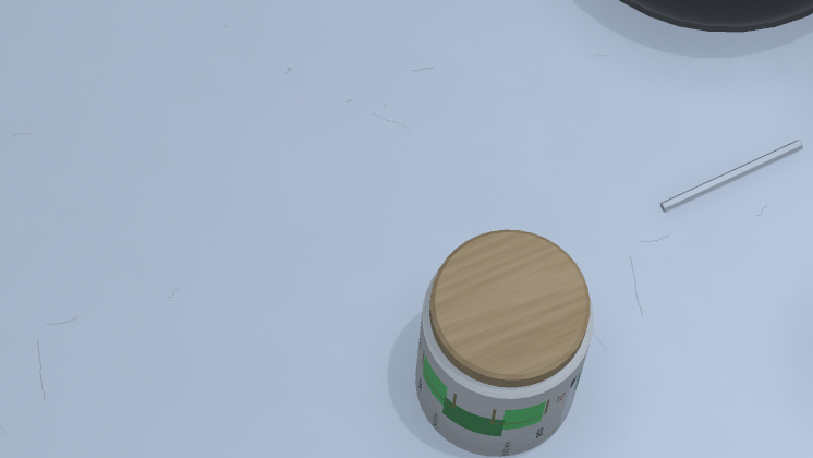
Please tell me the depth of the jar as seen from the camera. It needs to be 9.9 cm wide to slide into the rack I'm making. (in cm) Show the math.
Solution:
Real size ≈ 7.6 cm
Edges: (421, 326), (584, 359)
Size in pixels = √((584 − 421)² + (359 − 326)²) = 166 px
Focal length ≈ 2650 px
Distance = focal length × real size ÷ size in pixels = 2650 × 7.6 ÷ 166 = 121.3 cm
